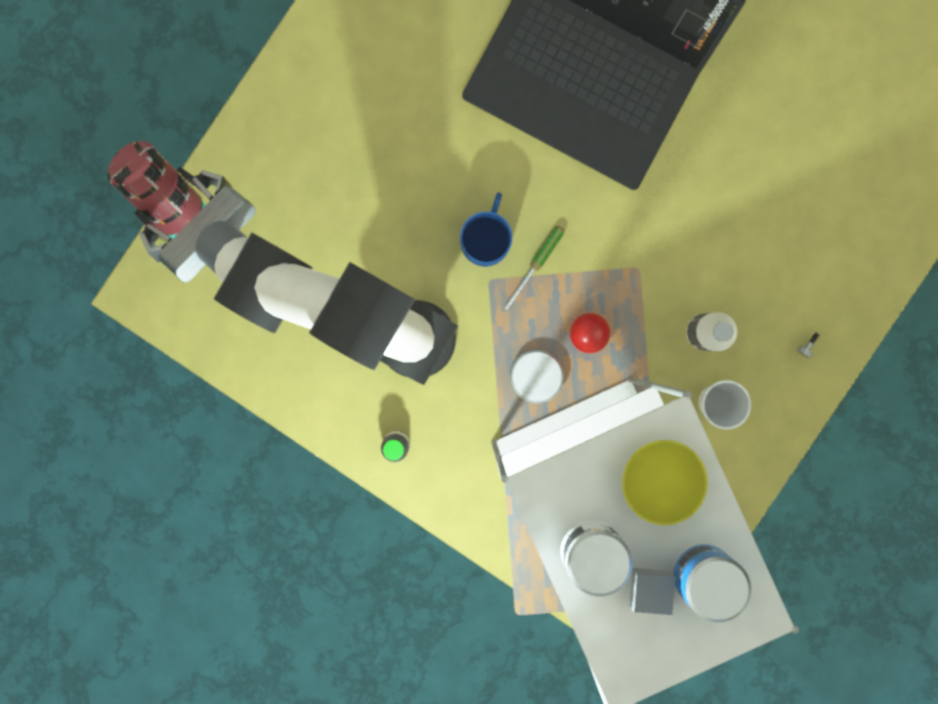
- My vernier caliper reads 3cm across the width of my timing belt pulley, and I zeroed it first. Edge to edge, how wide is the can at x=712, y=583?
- ~7cm
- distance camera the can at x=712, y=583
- ~172cm
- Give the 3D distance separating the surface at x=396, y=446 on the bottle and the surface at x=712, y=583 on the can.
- ~73cm
